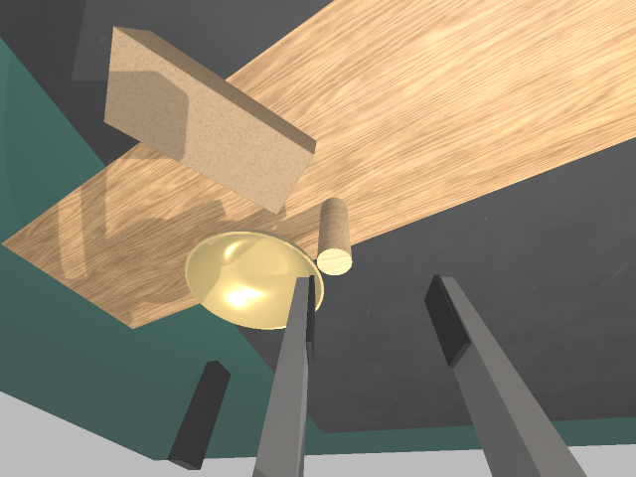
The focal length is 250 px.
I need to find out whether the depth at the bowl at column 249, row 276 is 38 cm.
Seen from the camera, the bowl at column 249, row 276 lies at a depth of 33.4 cm.
